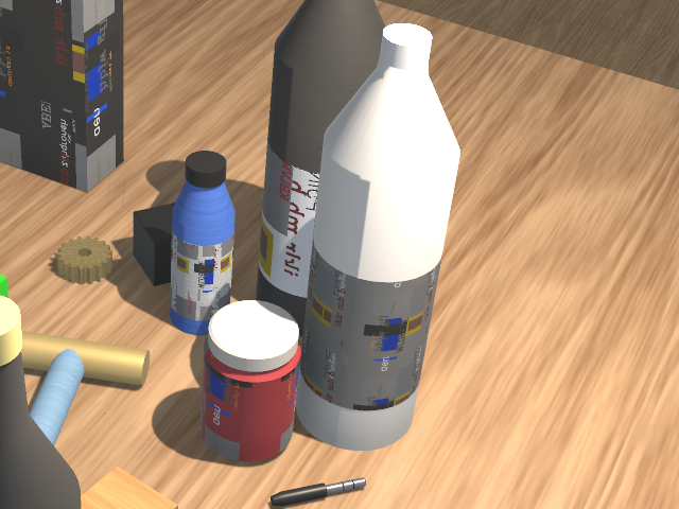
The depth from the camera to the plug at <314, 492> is 889 millimetres.
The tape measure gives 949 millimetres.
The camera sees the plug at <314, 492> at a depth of 949 millimetres.
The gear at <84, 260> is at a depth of 1127 millimetres.
